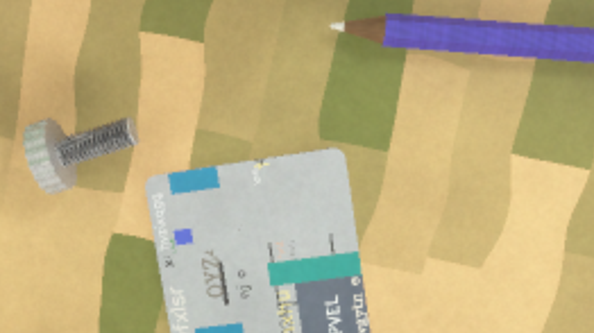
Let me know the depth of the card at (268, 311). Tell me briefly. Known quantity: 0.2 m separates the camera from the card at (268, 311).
In camera coordinates, the card at (268, 311) has a depth of 0.2 m.
